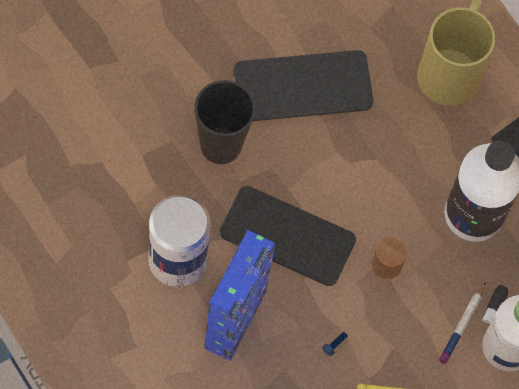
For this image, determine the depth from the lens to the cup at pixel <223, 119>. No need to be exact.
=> 2.3 metres
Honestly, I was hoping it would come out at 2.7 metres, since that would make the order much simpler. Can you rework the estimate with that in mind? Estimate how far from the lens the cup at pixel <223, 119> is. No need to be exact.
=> 2.3 metres
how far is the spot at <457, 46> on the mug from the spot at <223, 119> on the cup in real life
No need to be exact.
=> 0.3 metres
